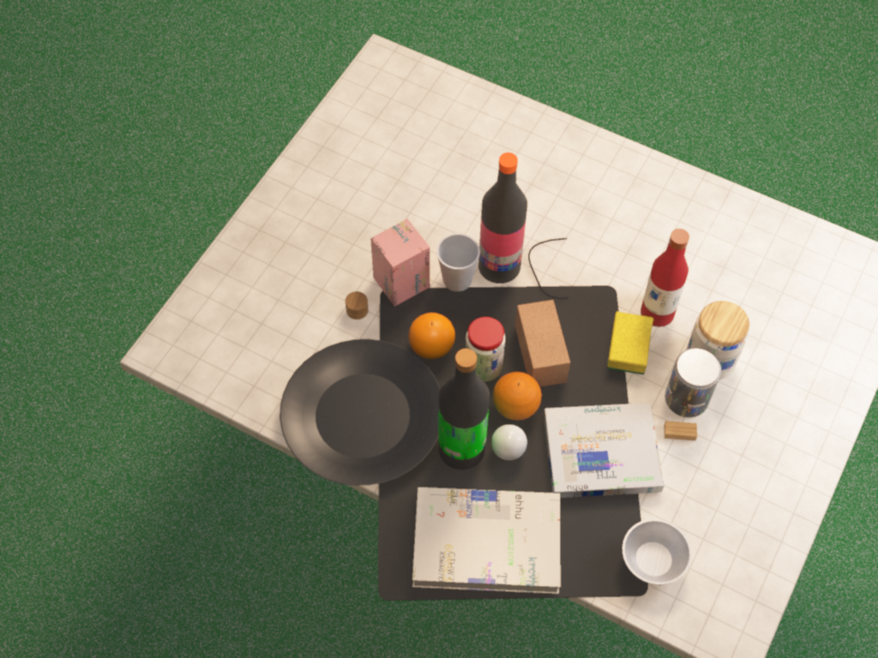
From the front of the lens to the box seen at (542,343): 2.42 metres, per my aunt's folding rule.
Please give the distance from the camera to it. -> That's 2.42 metres.
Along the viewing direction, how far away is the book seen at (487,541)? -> 2.26 metres from the camera.
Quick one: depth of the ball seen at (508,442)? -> The depth is 2.33 metres.
